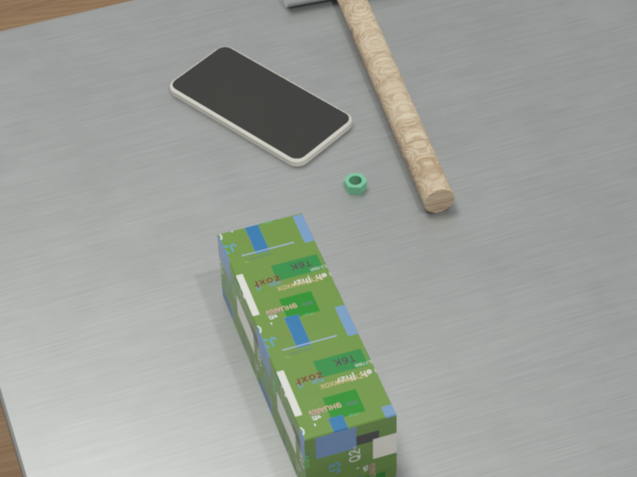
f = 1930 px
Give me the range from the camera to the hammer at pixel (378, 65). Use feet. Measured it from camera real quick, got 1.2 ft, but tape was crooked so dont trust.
Estimated at 5.3 ft.

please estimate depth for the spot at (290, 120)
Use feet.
Roughly 5.2 ft.

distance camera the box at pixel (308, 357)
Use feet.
That's 4.4 ft.

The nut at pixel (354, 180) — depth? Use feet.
Roughly 5.1 ft.

